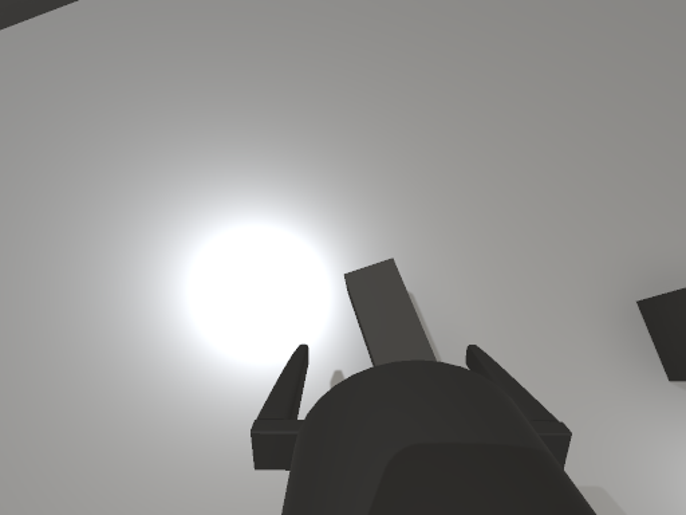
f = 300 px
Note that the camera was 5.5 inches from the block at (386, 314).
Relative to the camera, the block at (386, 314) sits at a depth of 5.5 inches.
